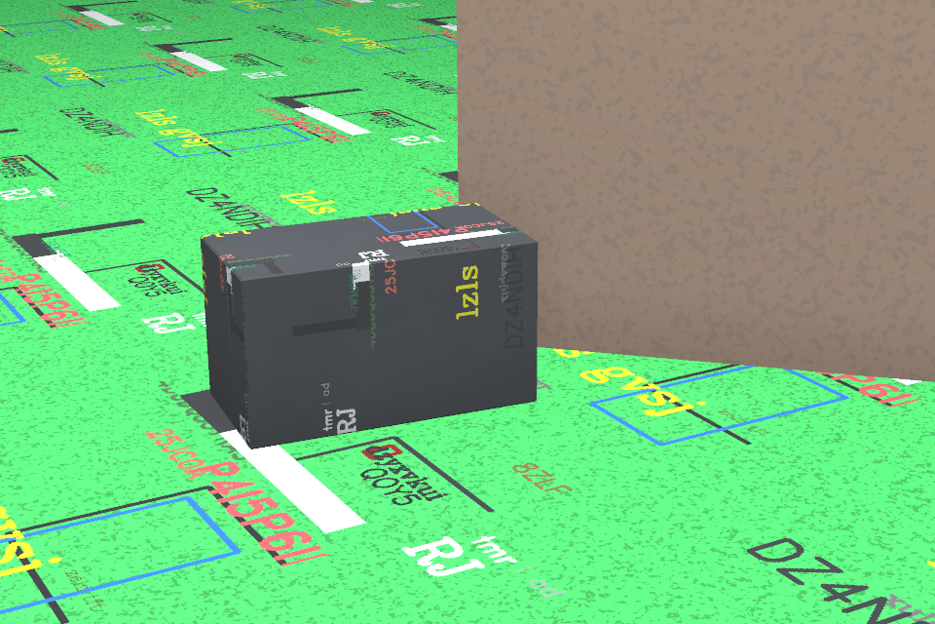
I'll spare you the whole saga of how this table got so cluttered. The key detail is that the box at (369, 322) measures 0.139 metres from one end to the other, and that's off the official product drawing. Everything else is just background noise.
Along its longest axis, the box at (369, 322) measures 0.139 metres.
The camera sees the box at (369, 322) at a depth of 0.651 metres.
